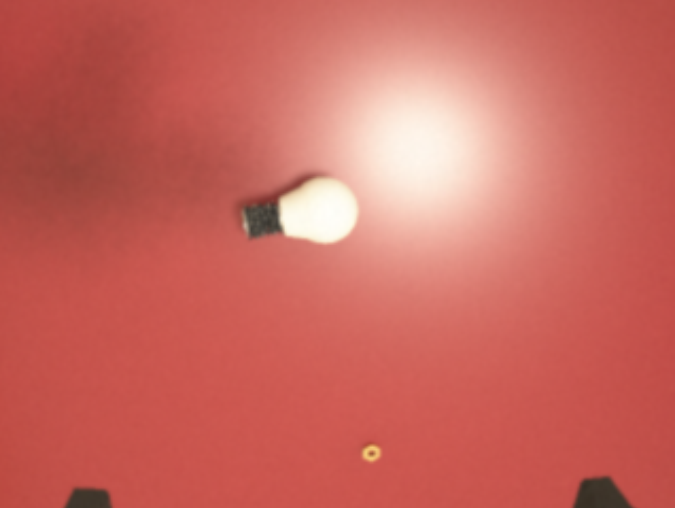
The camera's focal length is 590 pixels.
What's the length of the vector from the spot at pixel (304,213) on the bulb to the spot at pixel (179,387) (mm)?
182 mm
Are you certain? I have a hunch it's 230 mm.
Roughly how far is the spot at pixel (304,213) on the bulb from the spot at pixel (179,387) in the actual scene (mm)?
182 mm
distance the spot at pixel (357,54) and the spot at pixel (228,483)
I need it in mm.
363 mm
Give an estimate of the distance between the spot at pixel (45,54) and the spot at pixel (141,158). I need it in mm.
110 mm
